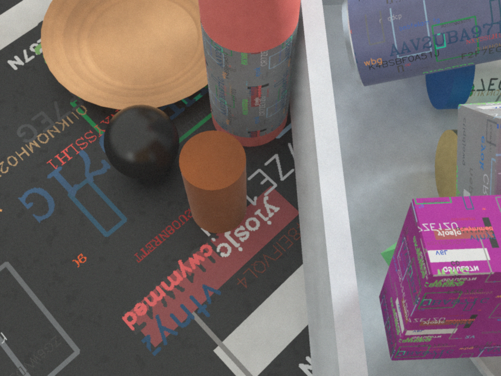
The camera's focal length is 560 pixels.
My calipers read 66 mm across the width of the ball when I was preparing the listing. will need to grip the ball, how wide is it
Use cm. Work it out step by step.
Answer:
True size: about 6.6 cm (as stated)
There's nothing to calculate: the width is 6.6 cm.
